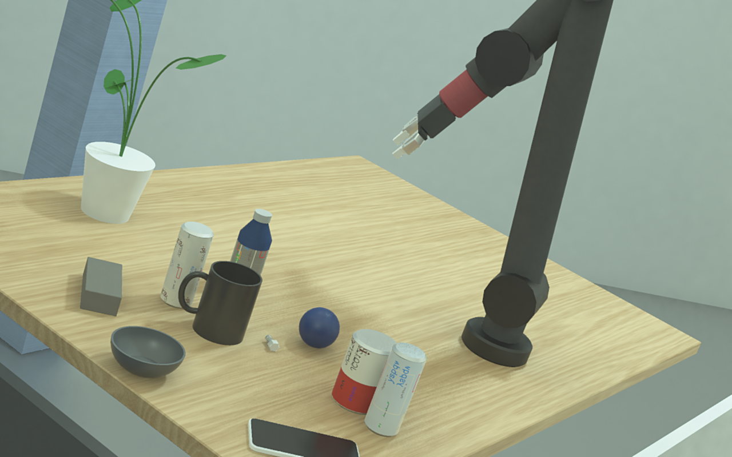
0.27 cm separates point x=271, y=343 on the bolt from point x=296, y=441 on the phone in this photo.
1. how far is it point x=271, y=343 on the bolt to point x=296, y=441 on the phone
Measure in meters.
0.27 cm can't be right. It looks like about 0.27 m.
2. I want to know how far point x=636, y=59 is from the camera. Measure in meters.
4.99 m
